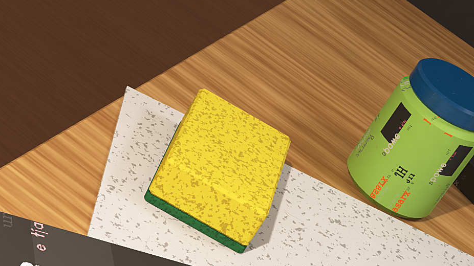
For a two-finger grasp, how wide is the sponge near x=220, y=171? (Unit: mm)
around 73 mm

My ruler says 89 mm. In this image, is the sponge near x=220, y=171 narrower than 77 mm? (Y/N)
N

